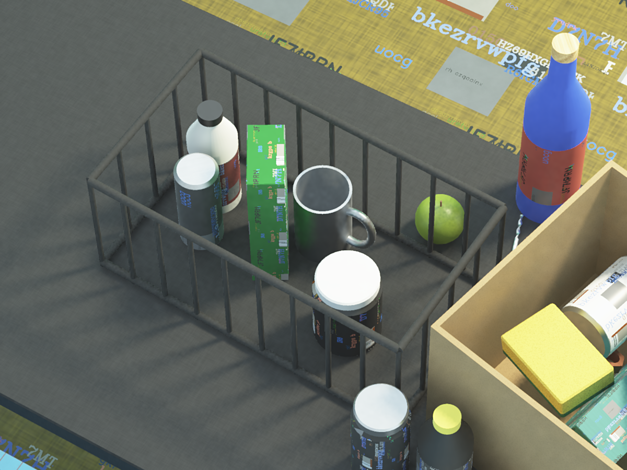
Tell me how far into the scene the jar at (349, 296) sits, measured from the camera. 8.7 ft
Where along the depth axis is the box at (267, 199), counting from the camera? 8.7 ft
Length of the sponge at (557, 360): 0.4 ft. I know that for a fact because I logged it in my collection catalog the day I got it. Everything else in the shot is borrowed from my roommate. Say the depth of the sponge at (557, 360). 8.8 ft
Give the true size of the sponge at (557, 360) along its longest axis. 0.4 ft
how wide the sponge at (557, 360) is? 0.3 ft
